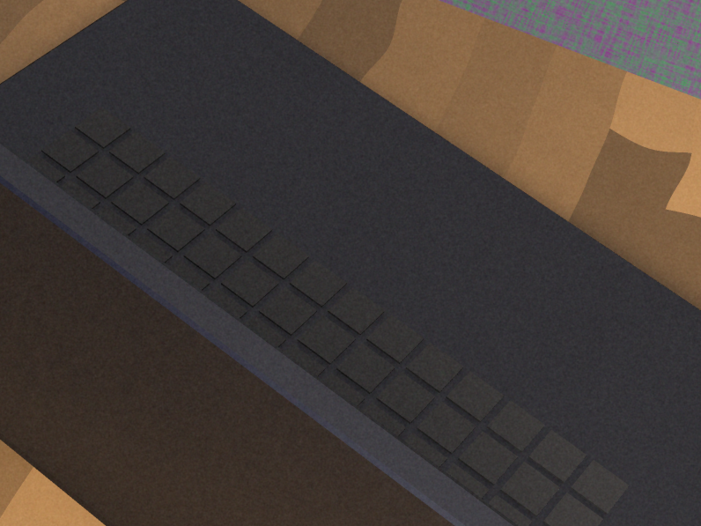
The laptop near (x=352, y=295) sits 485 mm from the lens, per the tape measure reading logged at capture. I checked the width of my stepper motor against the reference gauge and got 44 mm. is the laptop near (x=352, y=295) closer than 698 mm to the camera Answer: Yes
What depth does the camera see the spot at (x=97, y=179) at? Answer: 497 mm
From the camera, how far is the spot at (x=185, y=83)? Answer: 533 mm
